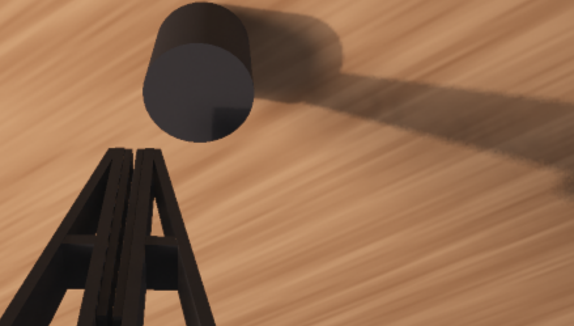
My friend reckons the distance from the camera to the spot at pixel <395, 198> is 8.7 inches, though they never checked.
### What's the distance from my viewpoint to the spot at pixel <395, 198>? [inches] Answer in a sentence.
The camera is separated from the spot at pixel <395, 198> by 7.4 inches.

